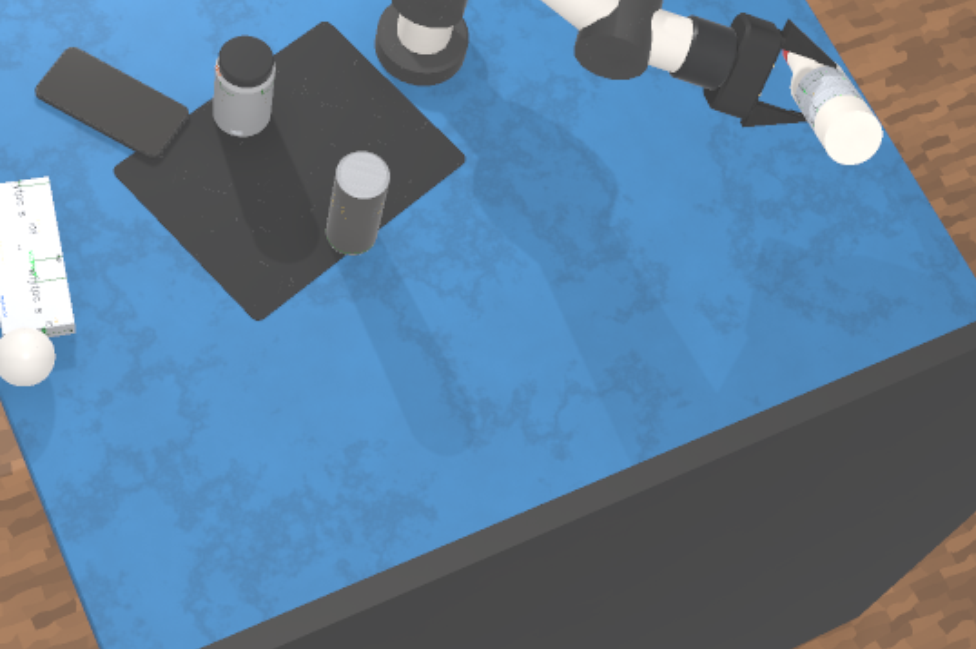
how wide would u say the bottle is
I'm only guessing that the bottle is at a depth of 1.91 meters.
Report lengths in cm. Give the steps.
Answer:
Distance from the camera ≈ 200.9 cm
Edges: (806, 117), (853, 86)
Apparent size = √((853 − 806)² + (117 − 86)²) = 56 px
Focal length ≈ 1960 px
Real size = distance from the camera × apparent size / focal length = 200.9 × 56 / 1960 = 5.7 cm
